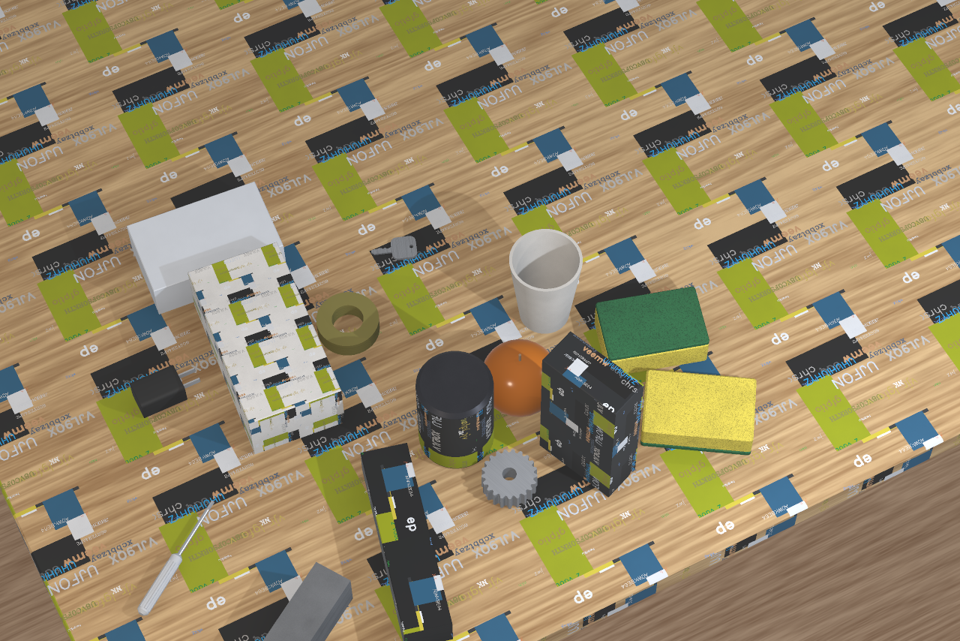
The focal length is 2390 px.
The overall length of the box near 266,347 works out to 0.2 m.
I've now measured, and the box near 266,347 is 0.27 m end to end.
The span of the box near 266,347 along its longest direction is 0.27 m.
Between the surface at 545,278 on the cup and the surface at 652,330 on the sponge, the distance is 0.17 m.
